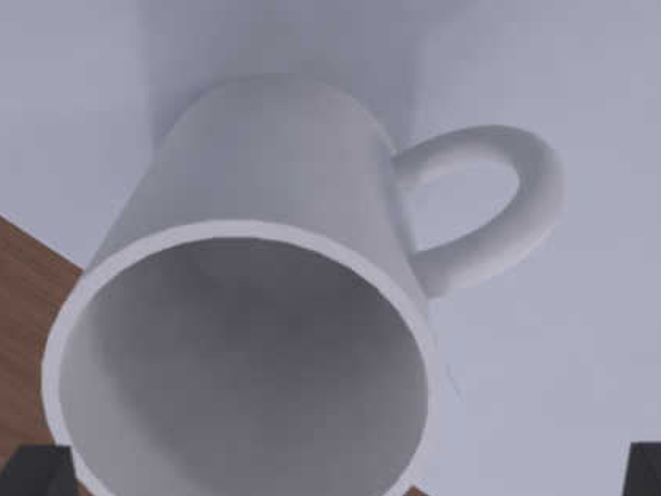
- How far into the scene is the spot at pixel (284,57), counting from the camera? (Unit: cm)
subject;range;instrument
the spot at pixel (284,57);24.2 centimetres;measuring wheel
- 24.2 cm.
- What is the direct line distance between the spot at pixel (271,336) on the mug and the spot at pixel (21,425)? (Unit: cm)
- About 123.7 cm.
